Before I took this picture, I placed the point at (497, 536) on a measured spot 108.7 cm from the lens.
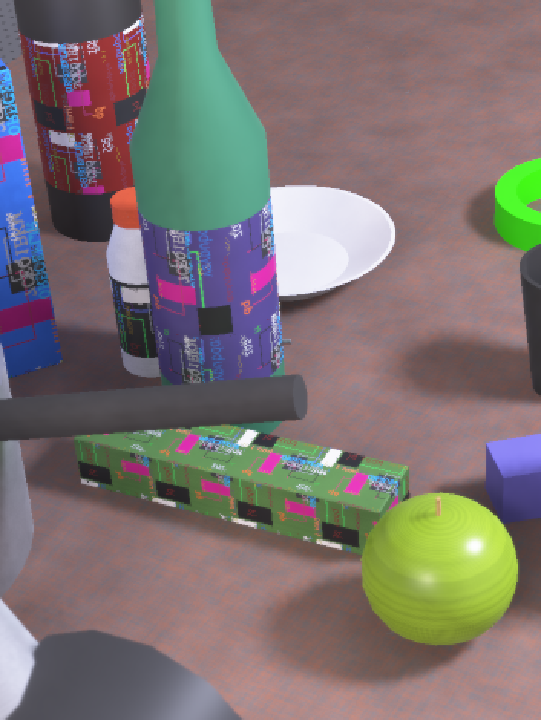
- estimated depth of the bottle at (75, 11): 149.8 cm
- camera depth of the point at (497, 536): 108.7 cm
